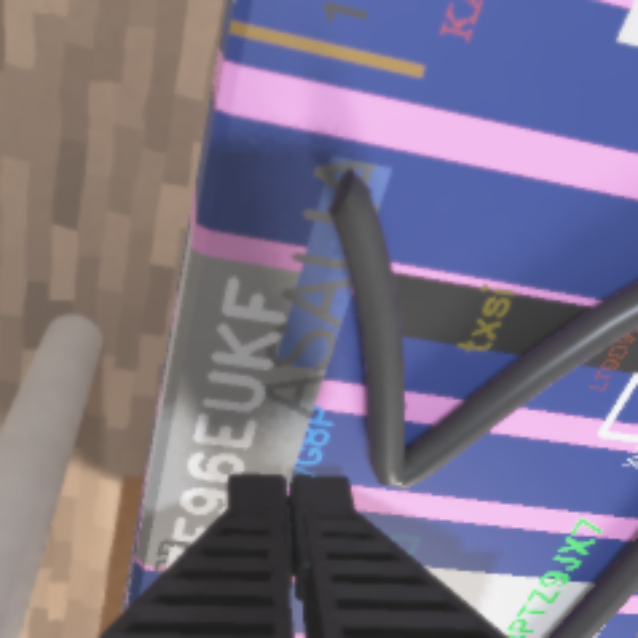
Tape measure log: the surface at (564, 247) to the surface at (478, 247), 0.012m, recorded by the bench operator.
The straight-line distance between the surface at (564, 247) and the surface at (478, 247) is 0.012m.
